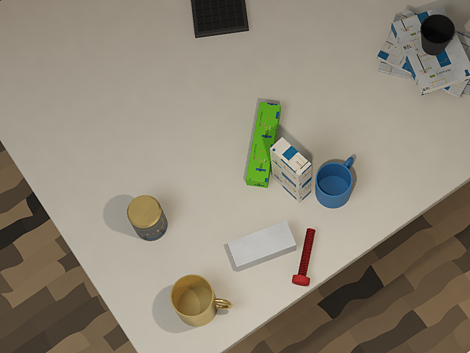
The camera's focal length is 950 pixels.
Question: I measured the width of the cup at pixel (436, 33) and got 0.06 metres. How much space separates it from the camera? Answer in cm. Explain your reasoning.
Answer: Real span = 6.0 cm, as given
Edge pixels: (420, 34), (453, 34)
Span in the image = 453 - 420 = 33 px
Distance = focal length * real span / span in the image = 950 * 6.0 / 33 = 172.7 cm
